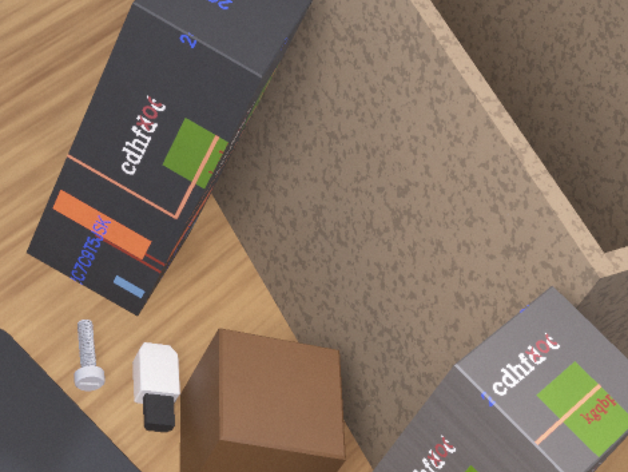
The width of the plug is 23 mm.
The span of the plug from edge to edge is 23 mm.
